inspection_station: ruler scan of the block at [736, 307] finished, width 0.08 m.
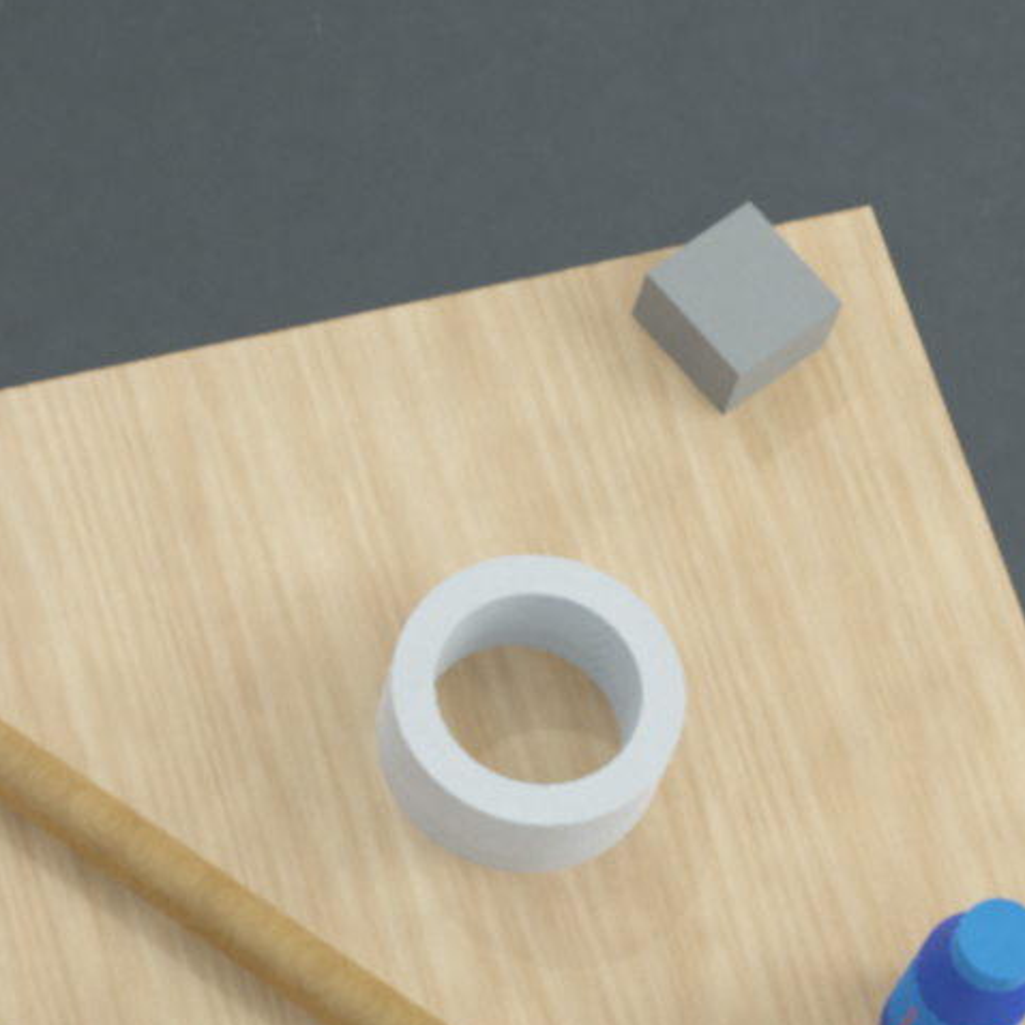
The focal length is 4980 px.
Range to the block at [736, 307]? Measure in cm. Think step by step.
Actual span = 8.0 cm, as given
Opposite edges: (676, 361), (795, 254)
Apparent span = √((795 - 676)² + (361 - 254)²) = 160 px
Depth = focal length · actual span / apparent span = 4980 · 8.0 / 160 = 249.0 cm
